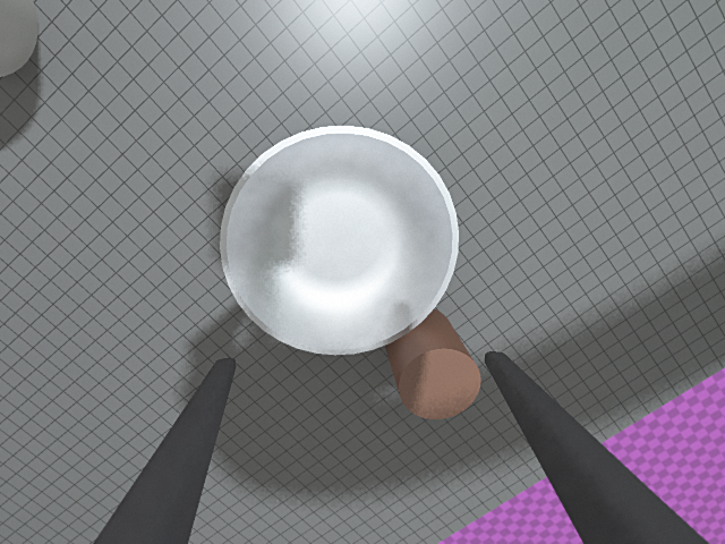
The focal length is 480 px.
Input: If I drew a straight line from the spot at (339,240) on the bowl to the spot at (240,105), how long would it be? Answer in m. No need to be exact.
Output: 0.08
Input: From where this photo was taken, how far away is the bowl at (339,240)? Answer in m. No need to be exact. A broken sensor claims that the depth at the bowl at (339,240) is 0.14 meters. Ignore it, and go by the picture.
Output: 0.25
